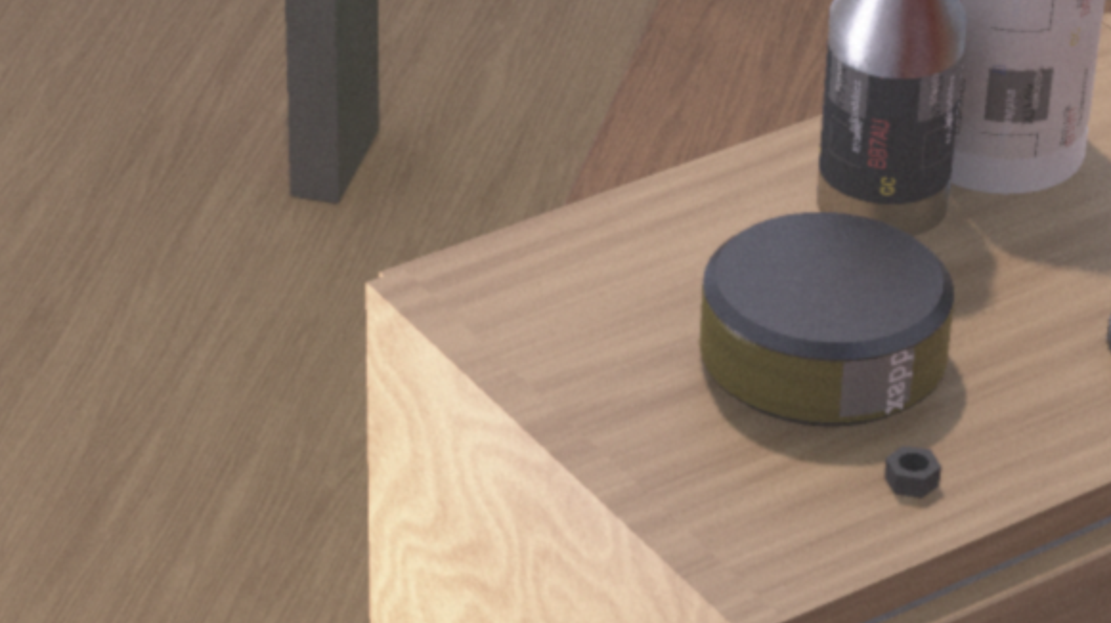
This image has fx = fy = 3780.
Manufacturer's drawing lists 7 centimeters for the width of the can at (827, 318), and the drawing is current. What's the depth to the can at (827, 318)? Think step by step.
Real size = 7.0 cm (your figure)
Edge pixels: (700, 319), (951, 319)
Size in the image = 951 − 700 = 251 px
Distance from the camera = focal length × real size / size in the image = 3780 × 7.0 / 251 = 105.4 cm
